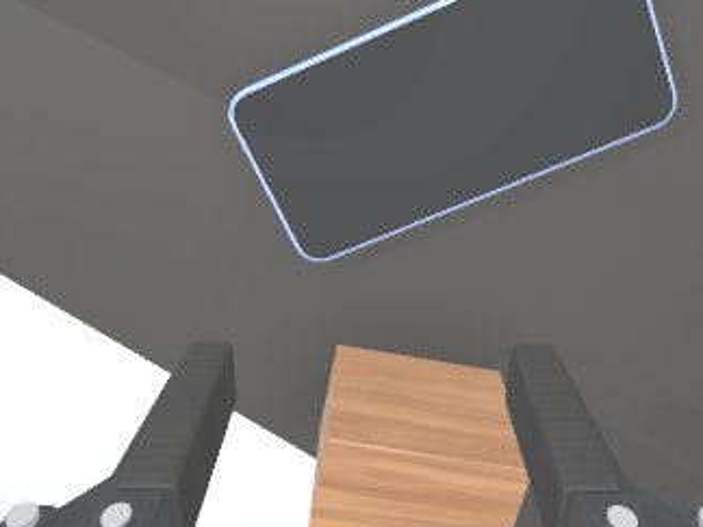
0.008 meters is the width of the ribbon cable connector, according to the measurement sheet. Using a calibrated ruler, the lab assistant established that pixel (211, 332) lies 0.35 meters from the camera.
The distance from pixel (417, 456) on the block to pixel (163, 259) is 0.171 meters.
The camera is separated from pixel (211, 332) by 0.35 meters.
